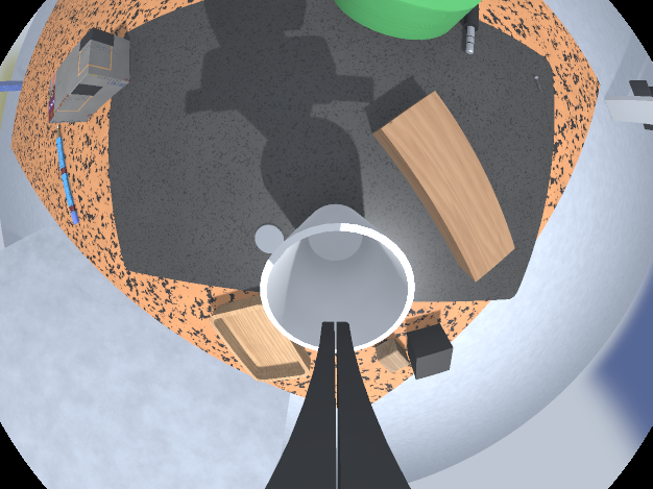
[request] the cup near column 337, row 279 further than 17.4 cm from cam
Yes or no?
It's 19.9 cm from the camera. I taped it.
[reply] yes
